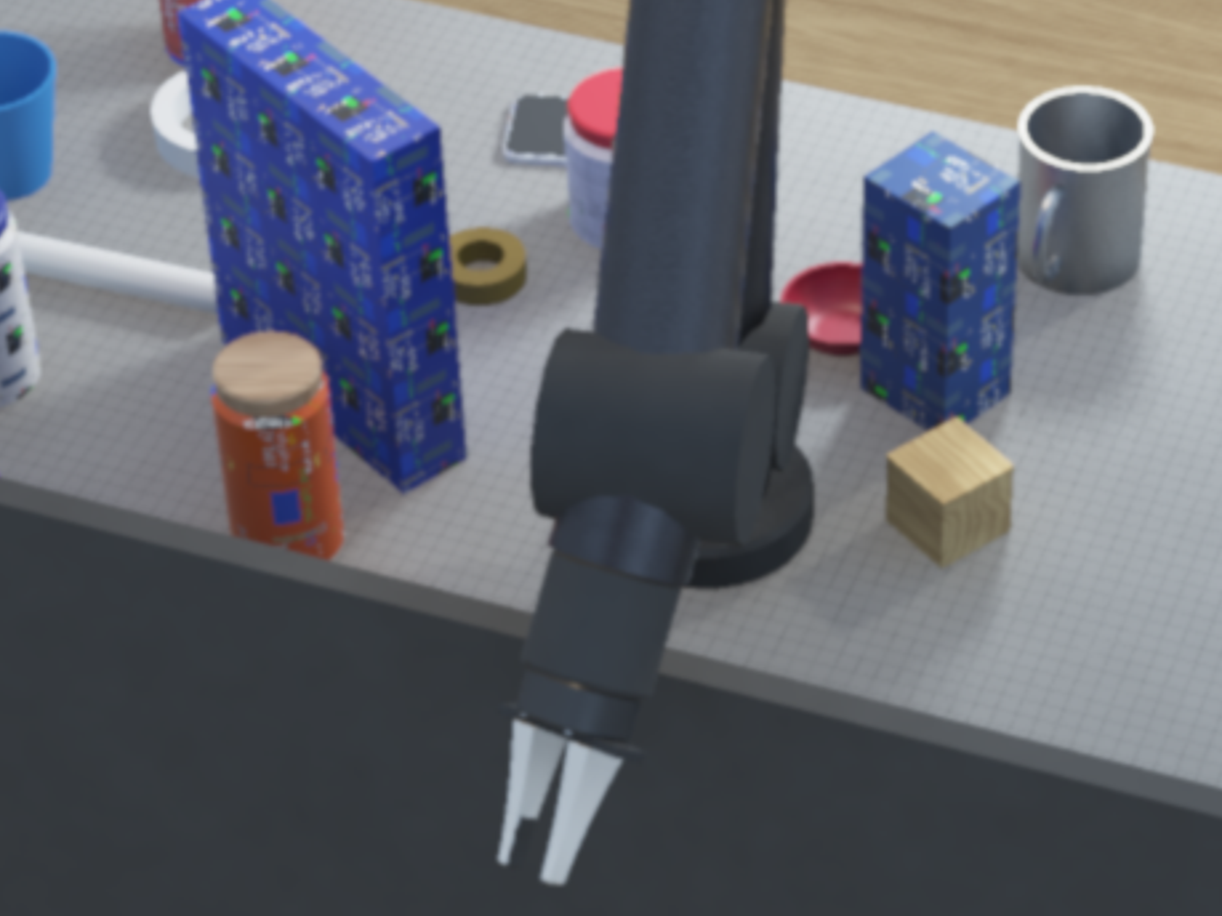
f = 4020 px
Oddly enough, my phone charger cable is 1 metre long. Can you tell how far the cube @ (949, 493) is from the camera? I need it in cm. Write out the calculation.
Physical span ≈ 8.3 cm
Edges: (892, 523), (1007, 461)
Span in pixels = sqrt((1007 - 892)^2 + (523 - 461)^2) = 131 px
Depth = focal length * physical span / span in pixels = 4020 * 8.3 / 131 = 254.7 cm
